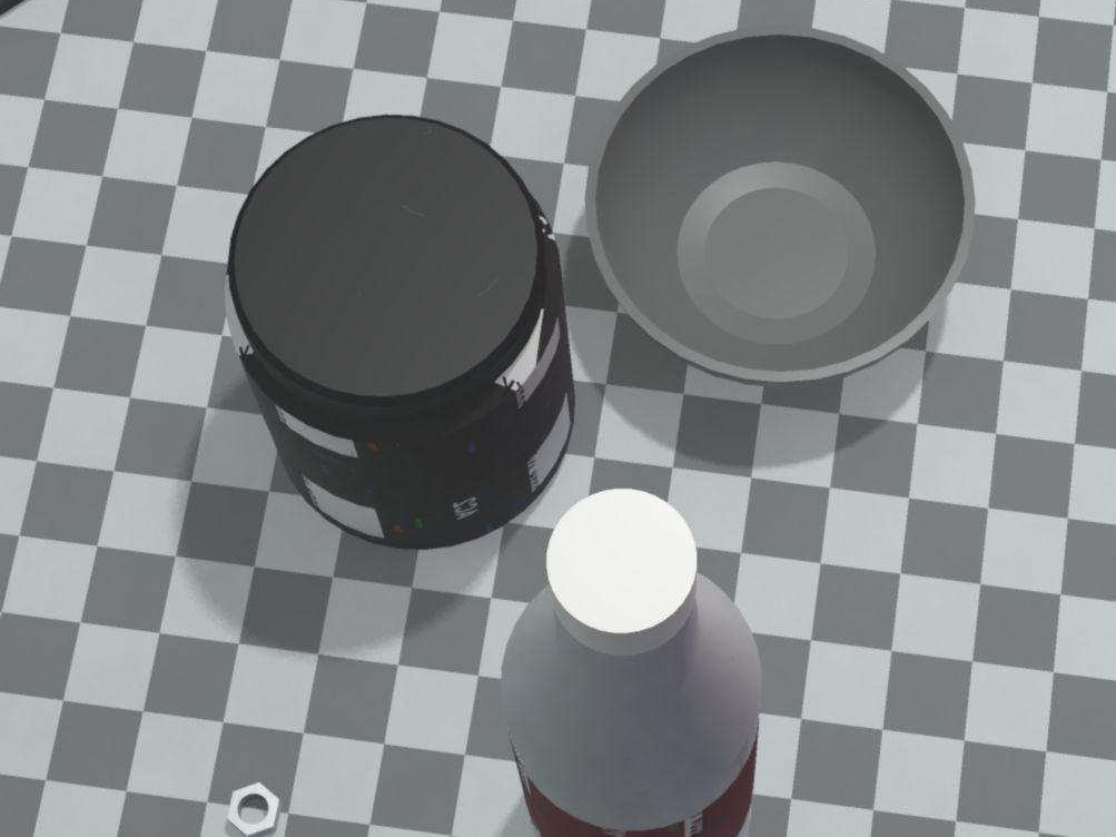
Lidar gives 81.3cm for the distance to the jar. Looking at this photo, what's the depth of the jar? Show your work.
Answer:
Depth ≈ 81.3 cm (as stated)
There's nothing to calculate: the depth is 81.3 cm.
